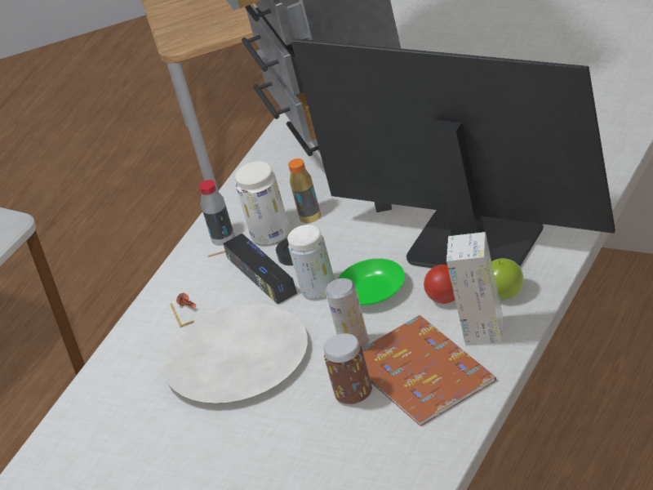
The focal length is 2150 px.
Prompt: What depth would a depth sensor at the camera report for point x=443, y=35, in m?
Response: 4.52 meters.

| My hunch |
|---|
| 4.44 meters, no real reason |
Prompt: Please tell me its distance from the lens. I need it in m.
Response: 4.52 meters.

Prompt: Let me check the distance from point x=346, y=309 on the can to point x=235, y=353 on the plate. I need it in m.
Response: 0.25 meters.

